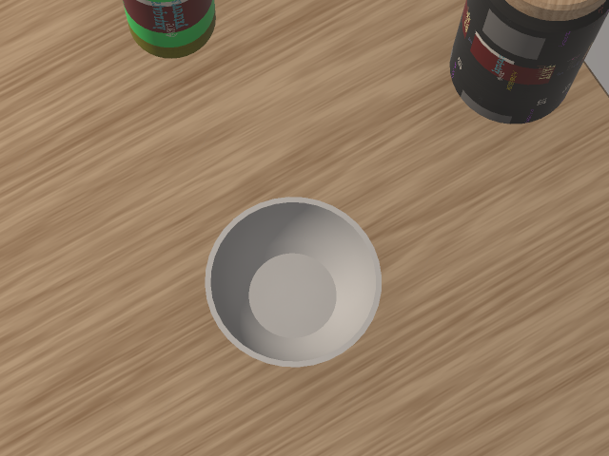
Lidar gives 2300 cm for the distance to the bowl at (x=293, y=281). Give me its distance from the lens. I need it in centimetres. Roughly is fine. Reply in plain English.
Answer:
It looks closer to 74 cm, so I'd double-check that 2300 cm.
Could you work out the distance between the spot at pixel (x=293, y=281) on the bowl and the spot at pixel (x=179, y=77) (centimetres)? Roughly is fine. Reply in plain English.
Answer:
Estimated: 14 cm.
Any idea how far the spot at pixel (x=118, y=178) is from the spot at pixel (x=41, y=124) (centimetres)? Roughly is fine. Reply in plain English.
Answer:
About 5 cm apart.
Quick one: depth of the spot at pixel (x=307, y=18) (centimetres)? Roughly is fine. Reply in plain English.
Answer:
About 80 cm.
